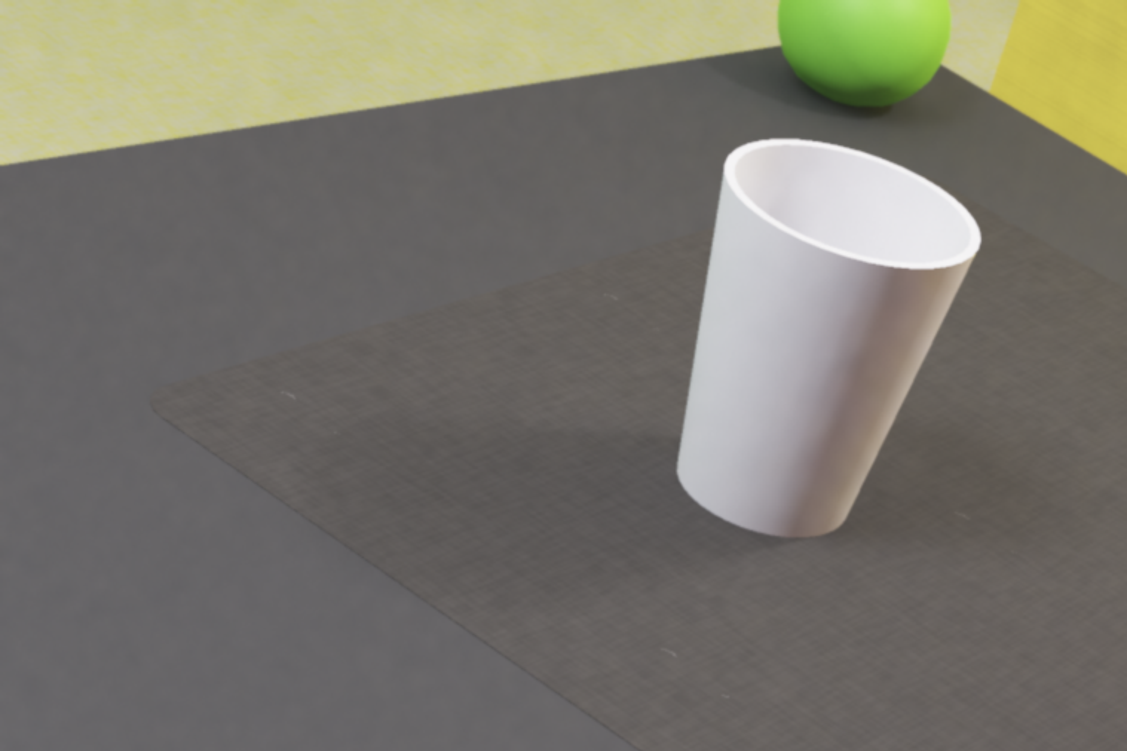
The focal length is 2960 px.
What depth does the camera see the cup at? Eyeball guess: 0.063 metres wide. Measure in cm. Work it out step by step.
Physical size: about 7.3 cm
Endpoints: (706, 291), (907, 390)
Size in pixels = sqrt((907 - 706)^2 + (390 - 291)^2) = 224 px
Distance = focal length * physical size / size in pixels = 2960 * 7.3 / 224 = 96.5 cm
